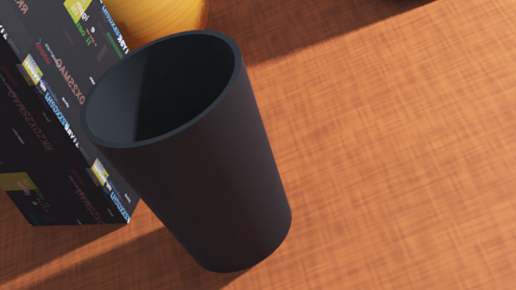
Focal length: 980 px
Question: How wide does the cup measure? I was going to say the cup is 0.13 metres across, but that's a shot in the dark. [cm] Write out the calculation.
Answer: Depth ≈ 42.9 cm
Endpoints: (144, 201), (256, 103)
Apparent size = √((256 − 144)² + (201 − 103)²) = 149 px
Physical size = depth × apparent size / focal length = 42.9 × 149 / 980 = 6.5 cm
